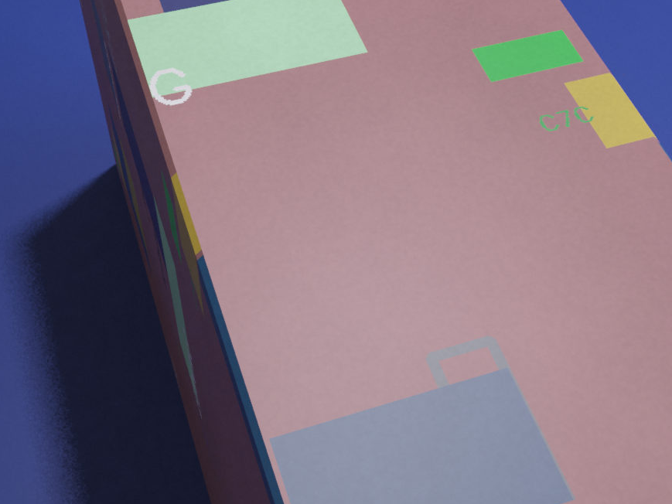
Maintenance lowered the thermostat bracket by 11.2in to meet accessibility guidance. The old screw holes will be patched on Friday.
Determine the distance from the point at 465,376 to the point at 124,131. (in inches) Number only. 5.2
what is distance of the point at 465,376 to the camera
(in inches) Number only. 4.2
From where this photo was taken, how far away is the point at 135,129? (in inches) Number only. 6.7
